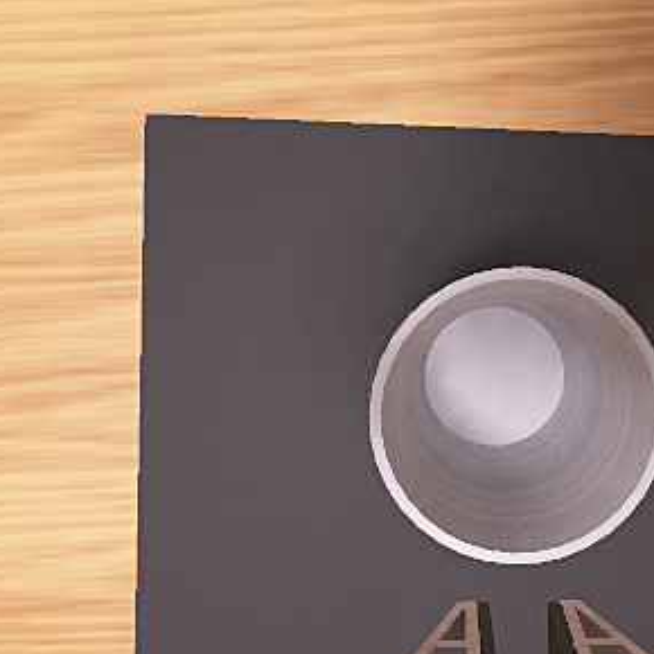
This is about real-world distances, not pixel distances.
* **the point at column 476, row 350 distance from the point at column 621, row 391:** 6.4 cm
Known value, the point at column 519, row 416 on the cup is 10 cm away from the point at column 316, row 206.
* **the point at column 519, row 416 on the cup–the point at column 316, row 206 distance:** 10 cm
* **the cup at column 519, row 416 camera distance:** 25.4 cm
